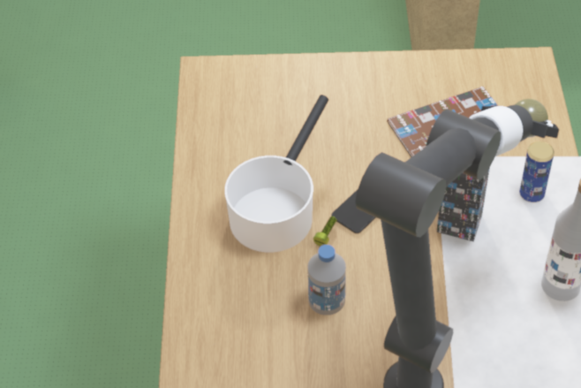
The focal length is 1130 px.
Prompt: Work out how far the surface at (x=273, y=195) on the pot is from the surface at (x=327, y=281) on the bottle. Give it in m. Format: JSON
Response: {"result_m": 0.32}

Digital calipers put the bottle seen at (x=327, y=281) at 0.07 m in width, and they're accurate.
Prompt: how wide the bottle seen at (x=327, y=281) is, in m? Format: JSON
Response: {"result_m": 0.07}

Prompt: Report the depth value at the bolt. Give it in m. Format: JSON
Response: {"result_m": 2.3}

